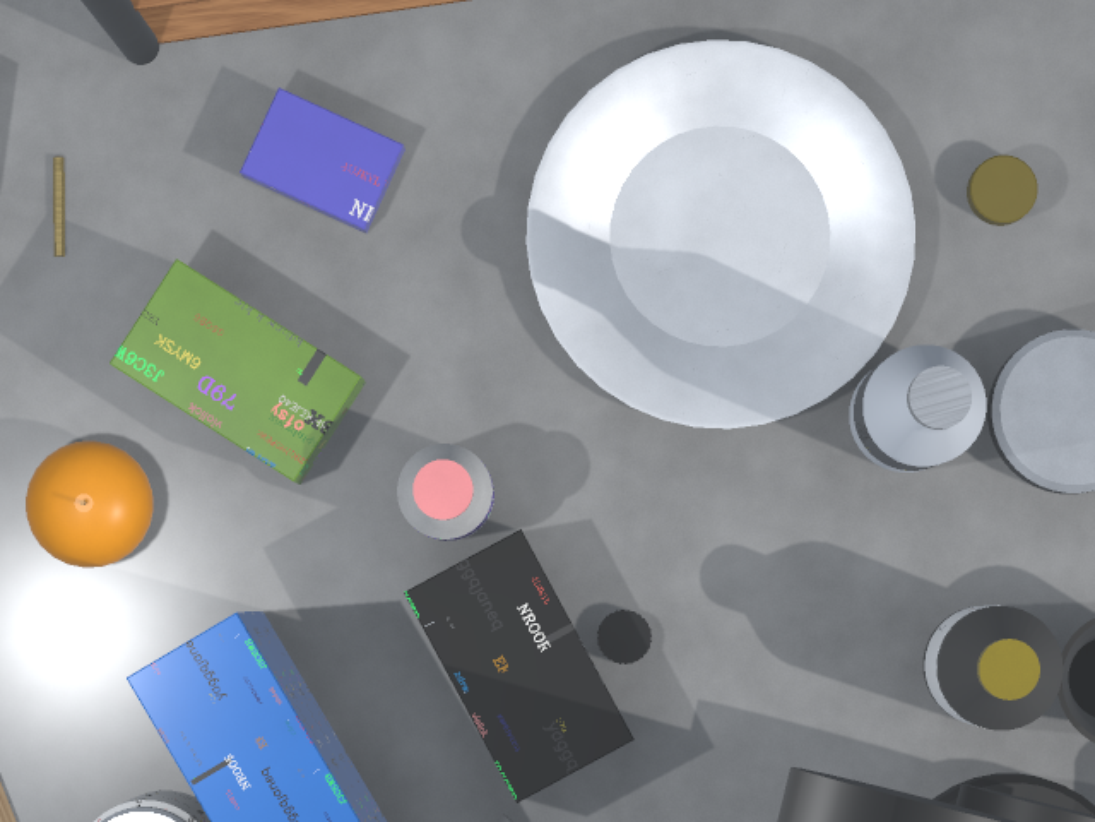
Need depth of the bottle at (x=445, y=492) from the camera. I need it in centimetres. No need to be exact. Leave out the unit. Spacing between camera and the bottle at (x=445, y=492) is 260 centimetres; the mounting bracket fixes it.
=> 260
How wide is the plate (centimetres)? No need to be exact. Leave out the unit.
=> 22
